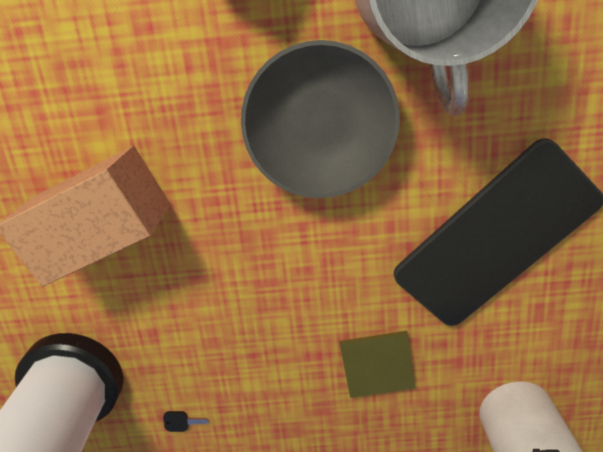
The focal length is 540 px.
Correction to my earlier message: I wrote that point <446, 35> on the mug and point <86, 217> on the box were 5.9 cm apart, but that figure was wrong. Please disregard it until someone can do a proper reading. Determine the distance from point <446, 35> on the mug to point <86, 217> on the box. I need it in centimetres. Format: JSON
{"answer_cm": 27.5}
